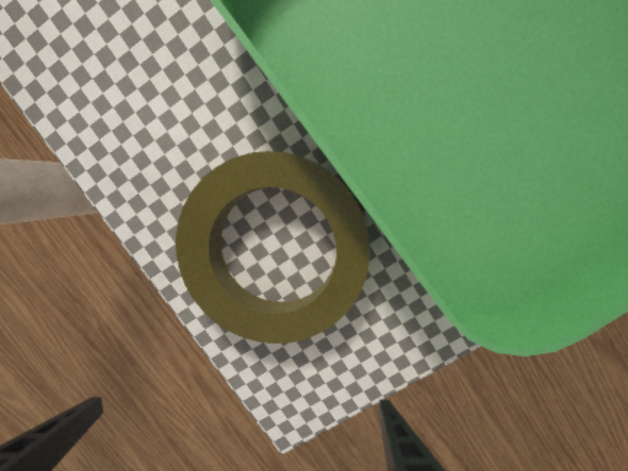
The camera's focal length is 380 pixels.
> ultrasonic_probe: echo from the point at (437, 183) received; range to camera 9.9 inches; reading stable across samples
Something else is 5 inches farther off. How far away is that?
14.9 inches
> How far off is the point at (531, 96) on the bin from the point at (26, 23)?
approx. 12.6 inches
